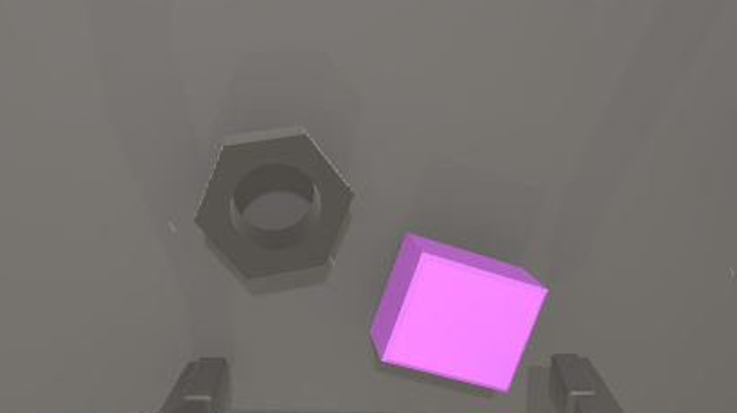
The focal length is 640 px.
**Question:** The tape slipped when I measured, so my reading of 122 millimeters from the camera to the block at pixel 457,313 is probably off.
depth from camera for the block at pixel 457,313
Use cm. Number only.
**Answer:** 16.2

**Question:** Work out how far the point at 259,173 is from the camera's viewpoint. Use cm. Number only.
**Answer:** 16.5

